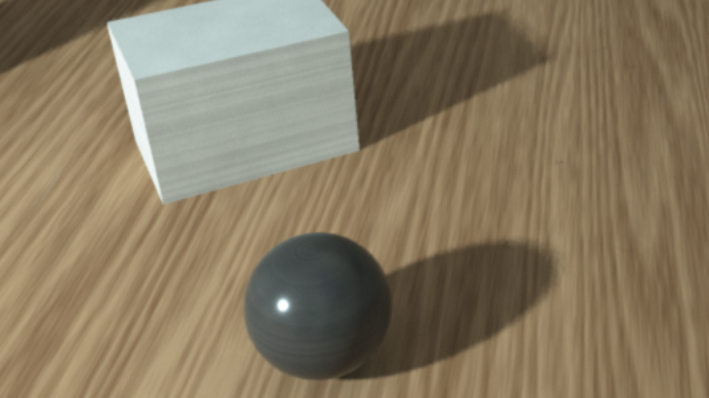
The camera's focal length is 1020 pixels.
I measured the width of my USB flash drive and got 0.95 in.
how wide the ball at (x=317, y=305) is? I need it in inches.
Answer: approximately 1.5 in
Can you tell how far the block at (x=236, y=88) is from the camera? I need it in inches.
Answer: approximately 13.2 in
